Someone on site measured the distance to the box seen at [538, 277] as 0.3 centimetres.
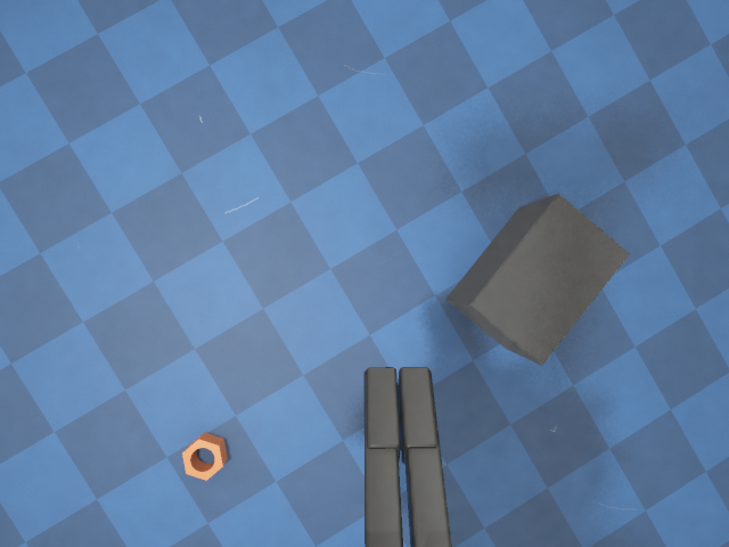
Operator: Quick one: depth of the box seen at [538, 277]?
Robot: I think there's been a mix-up: it looks like 20.6 centimetres, not 0.3 centimetres.
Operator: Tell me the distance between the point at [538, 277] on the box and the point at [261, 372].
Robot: Around 15.2 centimetres
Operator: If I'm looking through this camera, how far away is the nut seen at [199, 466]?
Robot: Around 23.8 centimetres
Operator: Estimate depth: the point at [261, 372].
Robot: Around 24.5 centimetres
